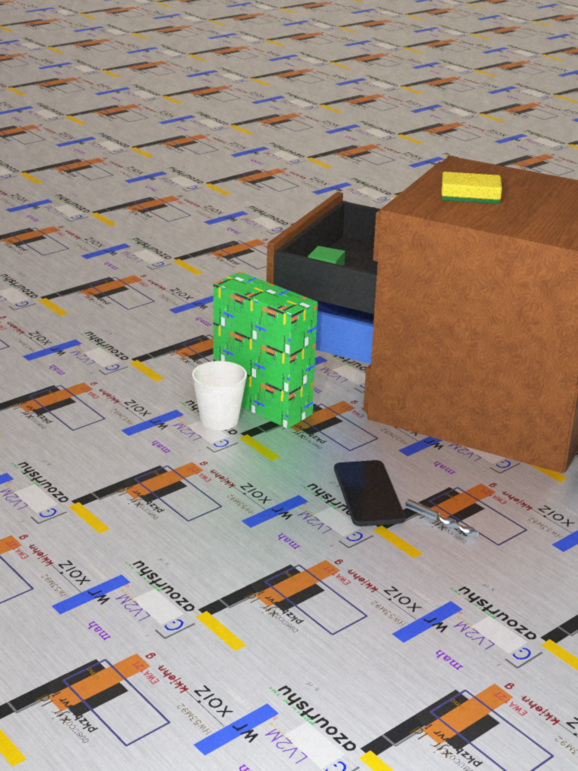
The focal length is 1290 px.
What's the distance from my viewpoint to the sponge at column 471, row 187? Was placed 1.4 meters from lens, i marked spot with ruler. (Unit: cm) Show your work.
Distance ≈ 140.0 cm (given)
There's nothing to calculate: the depth is 140.0 cm.
